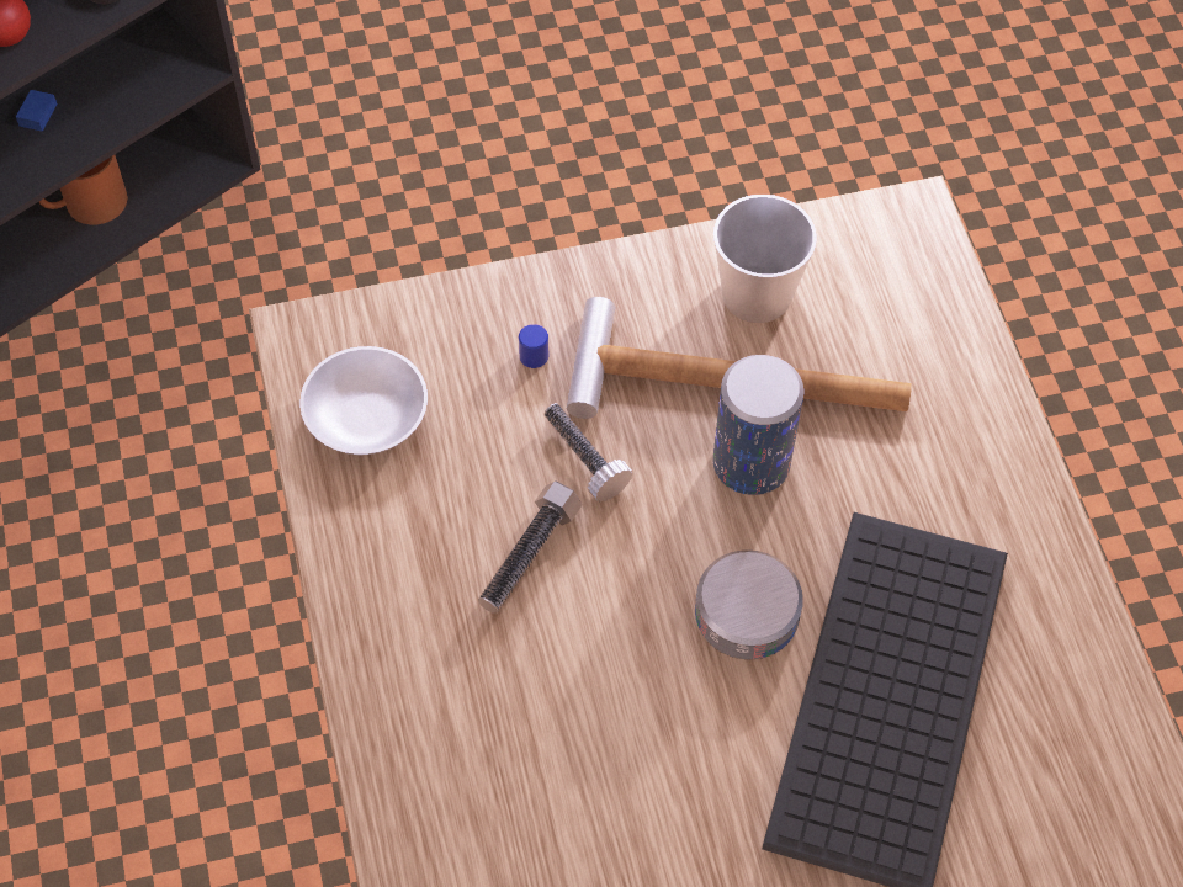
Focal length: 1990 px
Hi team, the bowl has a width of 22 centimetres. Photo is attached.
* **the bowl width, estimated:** 22 centimetres
